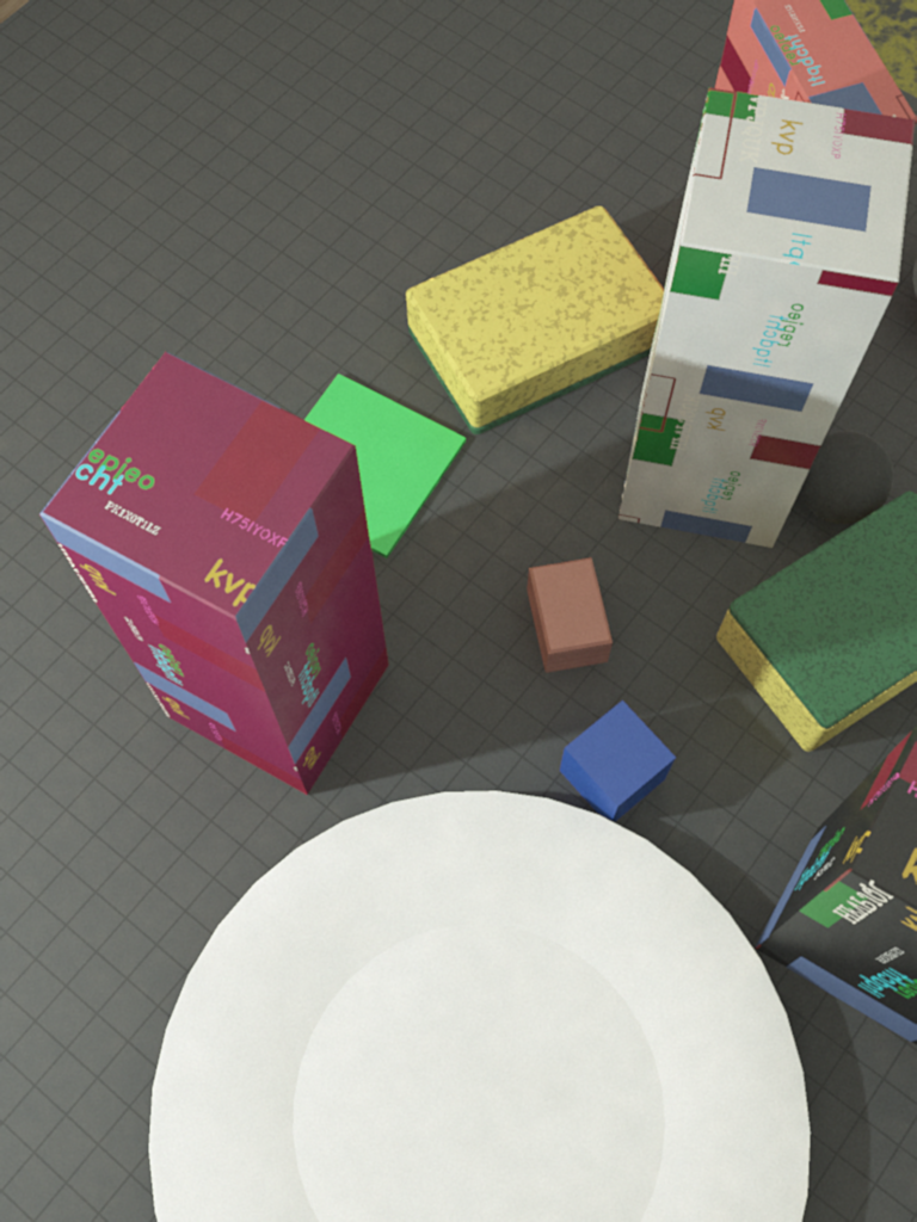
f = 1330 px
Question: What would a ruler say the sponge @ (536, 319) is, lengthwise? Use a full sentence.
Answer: The true length of the sponge @ (536, 319), not its pixel size, is 0.116 m.

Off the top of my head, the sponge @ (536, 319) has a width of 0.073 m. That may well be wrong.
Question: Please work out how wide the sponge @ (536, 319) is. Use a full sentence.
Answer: Measured across, the sponge @ (536, 319) comes to 0.078 m.

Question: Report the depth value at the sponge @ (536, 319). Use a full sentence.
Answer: Along the camera's viewing axis, the sponge @ (536, 319) is 0.641 m out.

